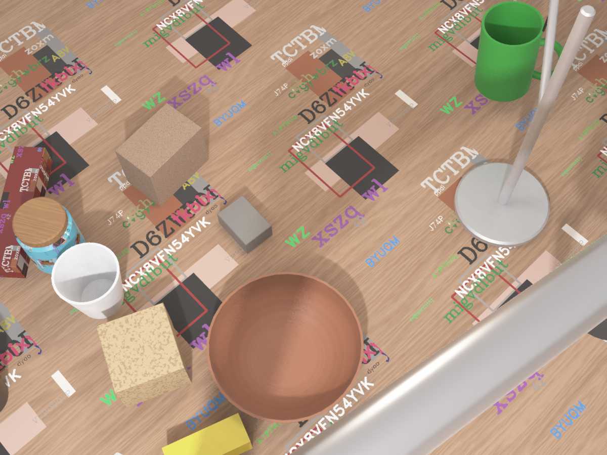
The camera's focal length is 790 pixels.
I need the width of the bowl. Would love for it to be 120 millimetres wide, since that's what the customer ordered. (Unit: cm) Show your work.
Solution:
Depth: about 95.7 cm
Edges: (206, 347), (363, 347)
Size in the image = 363 - 206 = 157 px
Actual size = depth * size in the image / focal length = 95.7 * 157 / 790 = 19.0 cm
